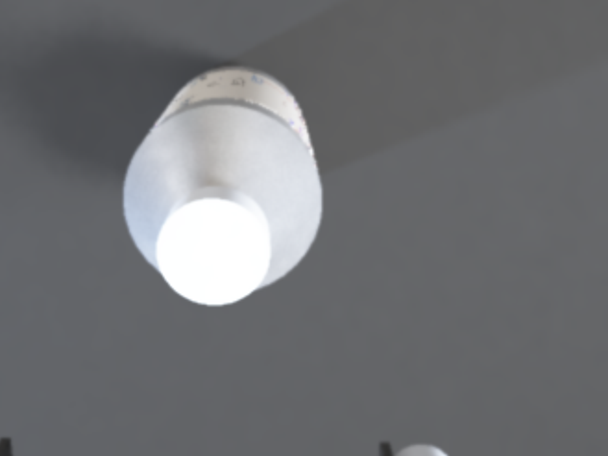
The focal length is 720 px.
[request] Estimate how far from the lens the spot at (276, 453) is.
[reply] around 387 millimetres
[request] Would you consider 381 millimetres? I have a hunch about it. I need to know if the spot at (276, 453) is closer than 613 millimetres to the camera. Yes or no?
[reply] yes
